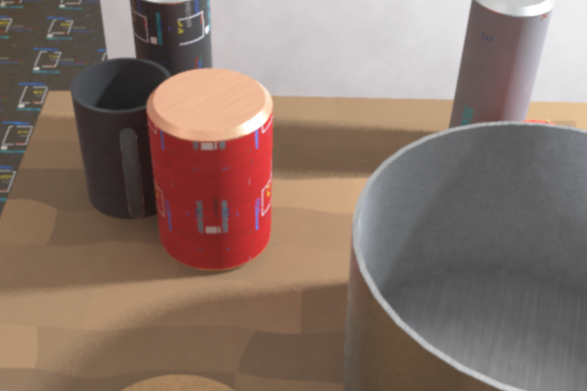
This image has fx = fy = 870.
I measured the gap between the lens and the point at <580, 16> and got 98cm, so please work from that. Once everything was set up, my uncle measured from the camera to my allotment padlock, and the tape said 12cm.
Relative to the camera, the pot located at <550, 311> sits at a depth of 53.3cm.
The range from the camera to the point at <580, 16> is 98cm.
